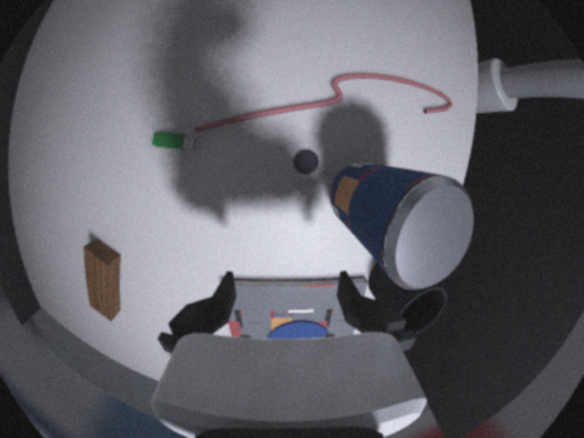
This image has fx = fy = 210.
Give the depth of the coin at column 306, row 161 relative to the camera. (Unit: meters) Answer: around 0.188 metres
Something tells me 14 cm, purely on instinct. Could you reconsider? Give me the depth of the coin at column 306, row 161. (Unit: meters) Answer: around 0.188 metres
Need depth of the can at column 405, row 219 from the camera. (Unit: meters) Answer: around 0.082 metres
